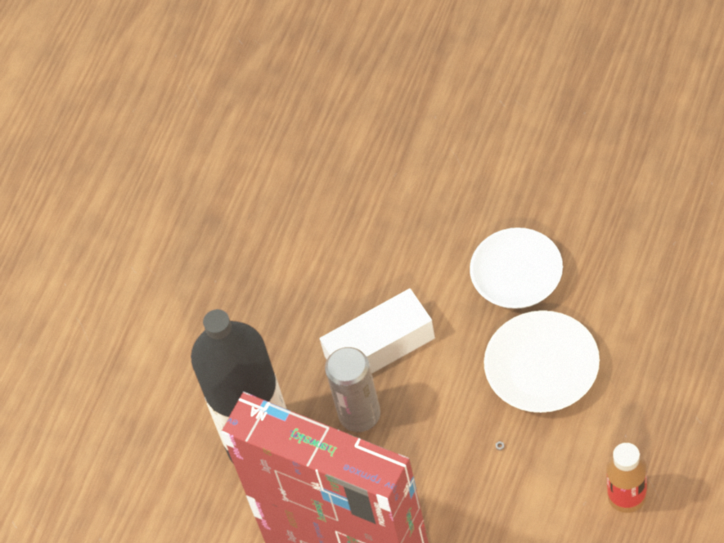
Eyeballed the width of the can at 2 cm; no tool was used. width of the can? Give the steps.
Distance from the camera ≈ 255.4 cm
Opposite edges: (332, 394), (373, 384)
Apparent span = √((373 - 332)² + (394 - 384)²) = 42 px
Focal length ≈ 2110 px
Actual span = distance from the camera × apparent span / focal length = 255.4 × 42 / 2110 = 5.1 cm
